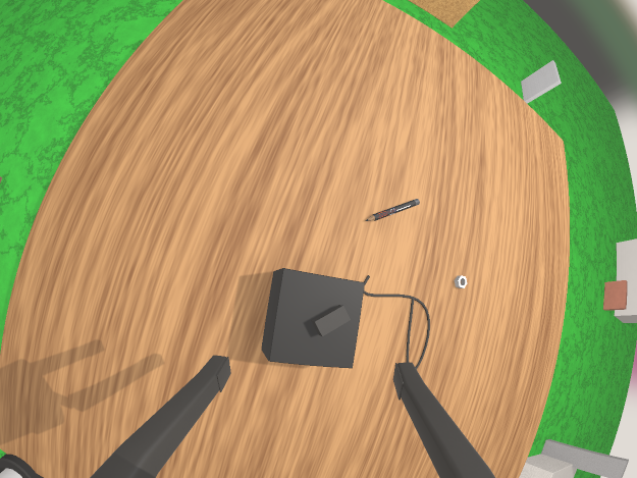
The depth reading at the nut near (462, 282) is 465 millimeters.
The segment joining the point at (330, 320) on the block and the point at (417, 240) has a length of 218 millimeters.
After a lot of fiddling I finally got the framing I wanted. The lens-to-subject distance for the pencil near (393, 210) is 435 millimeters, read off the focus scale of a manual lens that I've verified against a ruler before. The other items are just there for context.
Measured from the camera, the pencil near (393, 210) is 435 millimeters away.
